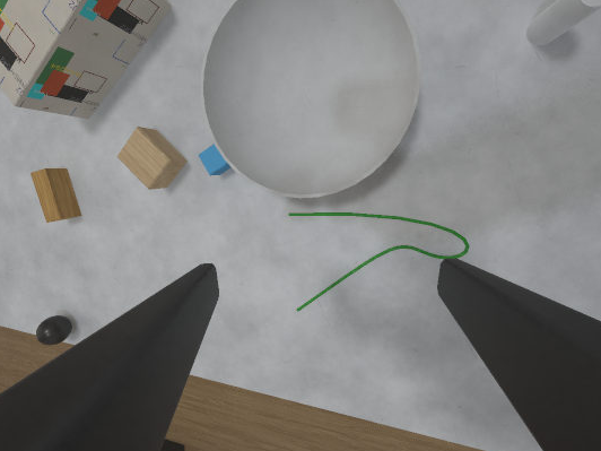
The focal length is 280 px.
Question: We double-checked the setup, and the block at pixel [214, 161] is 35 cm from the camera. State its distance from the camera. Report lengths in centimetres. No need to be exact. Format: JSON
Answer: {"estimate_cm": 35}

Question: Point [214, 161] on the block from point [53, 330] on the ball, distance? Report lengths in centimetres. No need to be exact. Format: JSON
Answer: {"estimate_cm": 40}

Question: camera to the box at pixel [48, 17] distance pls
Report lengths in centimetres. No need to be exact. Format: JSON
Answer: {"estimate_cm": 29}

